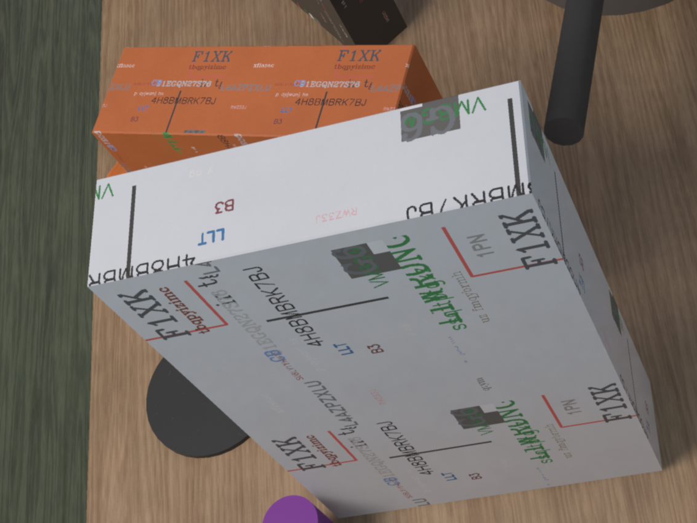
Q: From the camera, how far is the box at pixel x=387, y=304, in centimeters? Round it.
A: Roughly 60 cm from the viewpoint.
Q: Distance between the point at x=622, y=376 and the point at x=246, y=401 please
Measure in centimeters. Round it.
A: Roughly 18 cm in a straight line.
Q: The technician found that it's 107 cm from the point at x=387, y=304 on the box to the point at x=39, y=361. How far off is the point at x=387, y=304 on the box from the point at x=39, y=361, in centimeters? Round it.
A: Straight line: 107 cm.
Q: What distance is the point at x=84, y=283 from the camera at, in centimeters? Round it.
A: The camera is 176 cm from the point at x=84, y=283.
